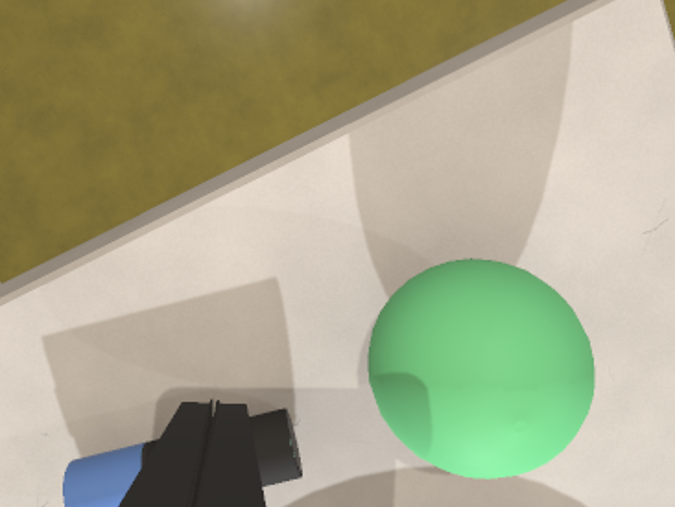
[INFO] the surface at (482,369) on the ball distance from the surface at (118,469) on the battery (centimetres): 11
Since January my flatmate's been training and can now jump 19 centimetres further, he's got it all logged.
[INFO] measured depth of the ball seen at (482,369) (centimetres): 14
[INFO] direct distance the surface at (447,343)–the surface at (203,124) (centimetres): 90
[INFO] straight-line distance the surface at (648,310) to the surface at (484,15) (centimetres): 90
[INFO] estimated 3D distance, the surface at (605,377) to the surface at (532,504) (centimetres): 5
